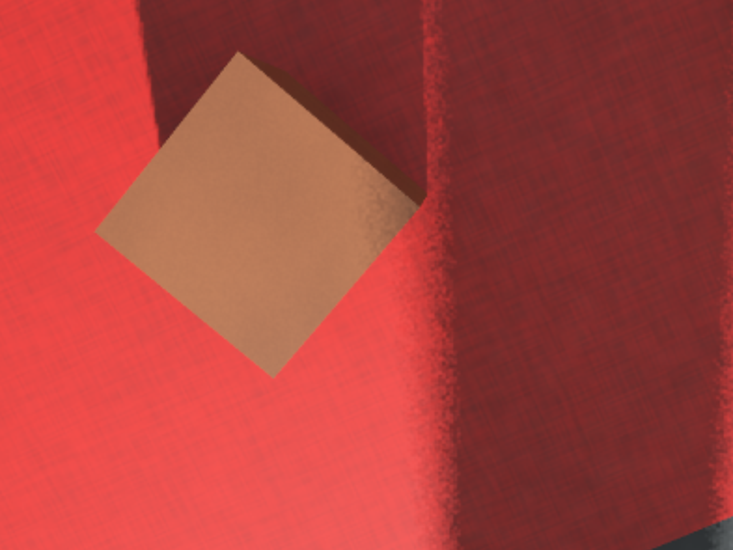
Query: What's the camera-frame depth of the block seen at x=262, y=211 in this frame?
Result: Close to 7.2 inches.
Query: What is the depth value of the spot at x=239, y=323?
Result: The spot at x=239, y=323 sits about 7.3 inches away.
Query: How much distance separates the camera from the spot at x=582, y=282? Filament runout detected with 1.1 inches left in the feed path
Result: About 8.9 inches from the camera.
